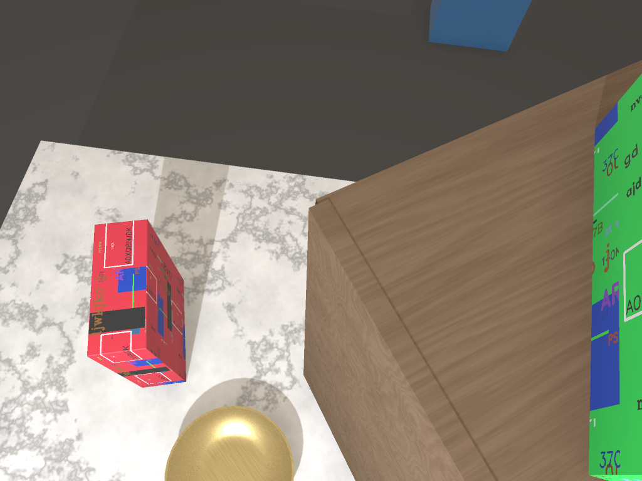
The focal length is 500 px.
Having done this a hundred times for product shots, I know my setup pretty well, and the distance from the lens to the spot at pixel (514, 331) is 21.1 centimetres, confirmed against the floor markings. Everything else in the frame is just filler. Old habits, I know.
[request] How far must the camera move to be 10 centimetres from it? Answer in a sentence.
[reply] Going by the figure you gave, it's 11.1 centimetres.
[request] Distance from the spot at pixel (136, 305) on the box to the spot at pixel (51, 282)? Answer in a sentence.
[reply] In the real scene, the spot at pixel (136, 305) on the box and the spot at pixel (51, 282) are separated by 26 centimetres, point to point.
